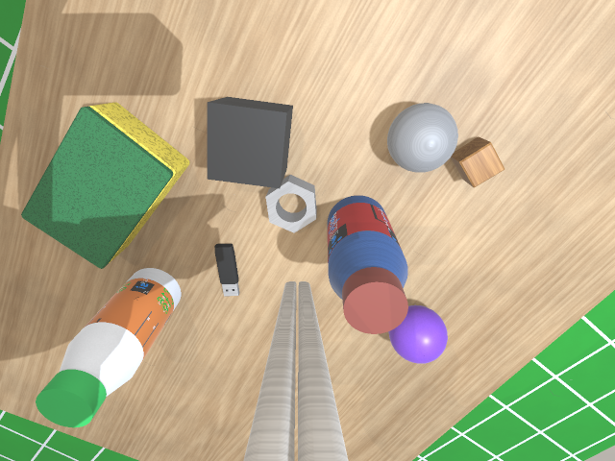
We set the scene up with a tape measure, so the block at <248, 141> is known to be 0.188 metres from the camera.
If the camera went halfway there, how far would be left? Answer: 0.094 metres
